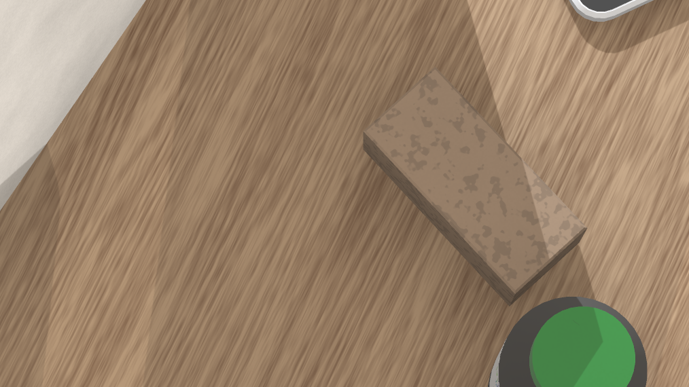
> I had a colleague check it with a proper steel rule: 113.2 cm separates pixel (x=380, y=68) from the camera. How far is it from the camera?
113.2 cm.
